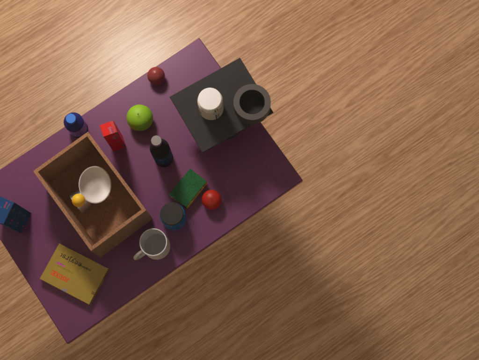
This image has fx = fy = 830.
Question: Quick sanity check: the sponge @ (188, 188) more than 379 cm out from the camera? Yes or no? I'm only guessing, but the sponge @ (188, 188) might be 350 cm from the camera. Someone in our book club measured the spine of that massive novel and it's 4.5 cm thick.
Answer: No.

